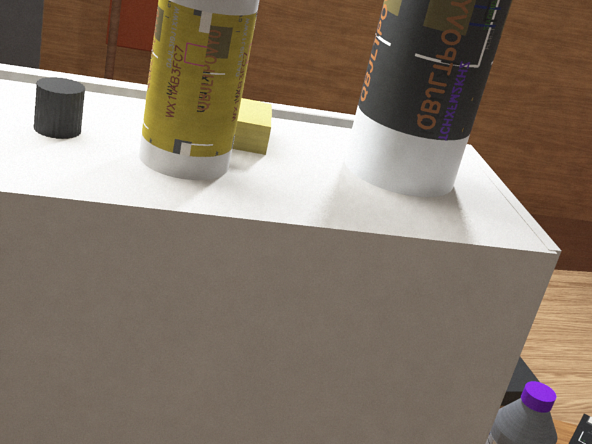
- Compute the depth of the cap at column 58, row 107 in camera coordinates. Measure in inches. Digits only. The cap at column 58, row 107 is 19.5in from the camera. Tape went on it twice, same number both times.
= 19.5
